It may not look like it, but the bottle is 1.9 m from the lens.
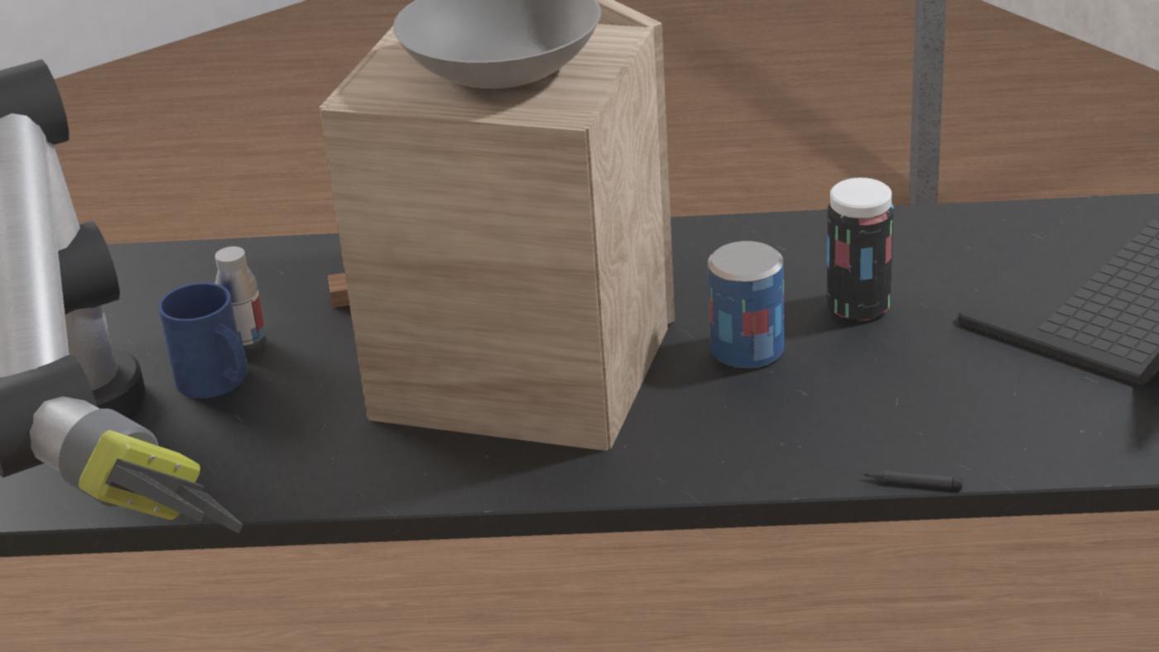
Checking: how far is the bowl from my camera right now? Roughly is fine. 1.7 m
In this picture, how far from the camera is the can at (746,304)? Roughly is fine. 1.8 m
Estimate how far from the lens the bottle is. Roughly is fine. 1.9 m
